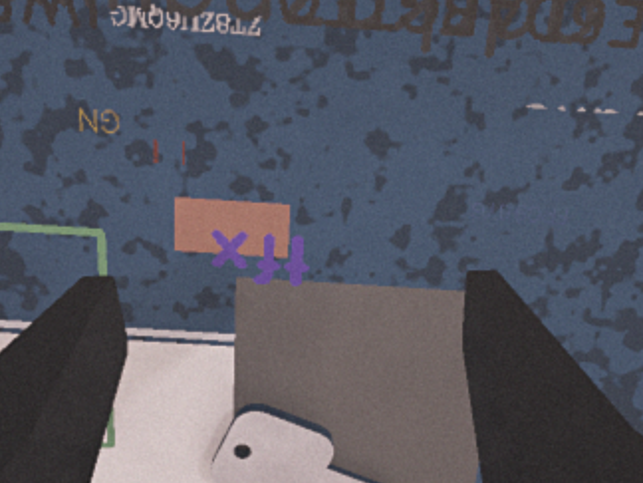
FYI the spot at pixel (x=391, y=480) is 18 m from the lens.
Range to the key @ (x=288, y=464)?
17.7 centimetres.
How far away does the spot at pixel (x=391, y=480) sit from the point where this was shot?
About 18.2 centimetres, going by the photo. Is 18 m a typo?
